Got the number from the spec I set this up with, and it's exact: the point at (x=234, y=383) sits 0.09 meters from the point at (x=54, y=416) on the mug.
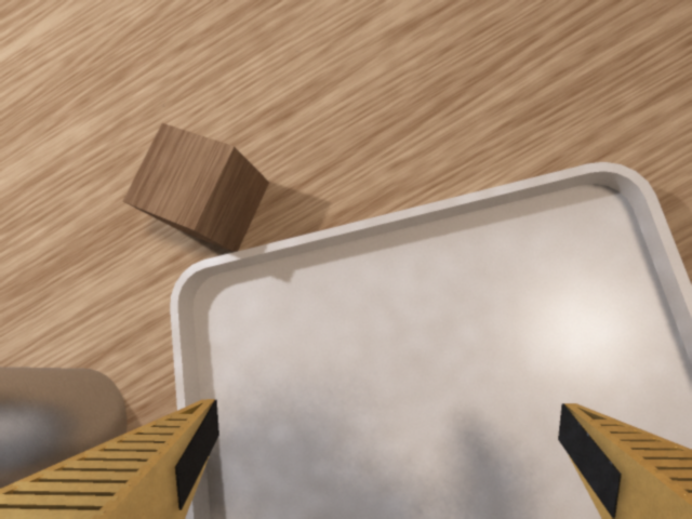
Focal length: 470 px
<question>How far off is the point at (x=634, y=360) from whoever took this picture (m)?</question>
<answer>Around 0.228 meters</answer>
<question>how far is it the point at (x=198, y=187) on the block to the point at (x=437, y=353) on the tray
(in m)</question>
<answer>Around 0.156 meters</answer>
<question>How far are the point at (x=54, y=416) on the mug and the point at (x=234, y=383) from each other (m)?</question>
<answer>0.09 meters</answer>
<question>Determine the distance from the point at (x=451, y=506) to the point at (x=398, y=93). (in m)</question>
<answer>Around 0.237 meters</answer>
